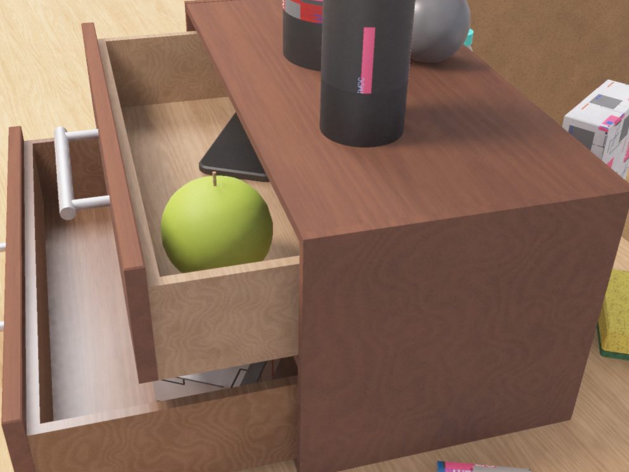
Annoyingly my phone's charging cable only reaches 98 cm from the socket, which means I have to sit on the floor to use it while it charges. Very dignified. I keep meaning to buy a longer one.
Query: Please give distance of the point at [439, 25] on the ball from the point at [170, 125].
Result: around 29 cm
